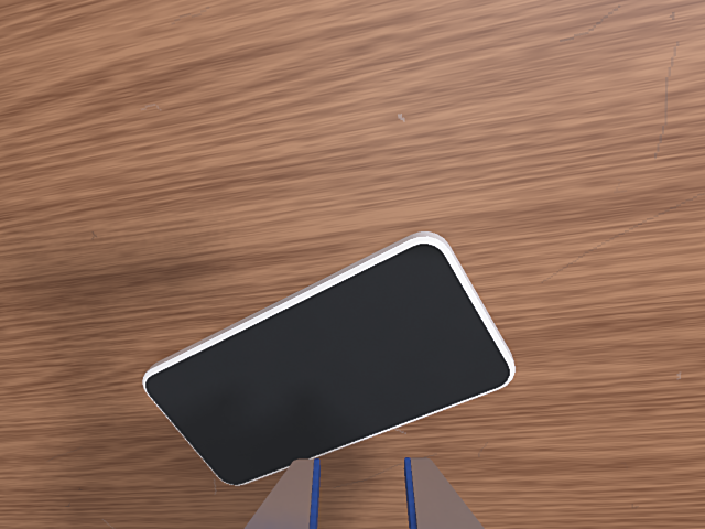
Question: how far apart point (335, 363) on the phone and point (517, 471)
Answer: My estimate is 97 mm.

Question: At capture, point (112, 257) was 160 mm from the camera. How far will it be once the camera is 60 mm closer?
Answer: It works out to 100 mm.

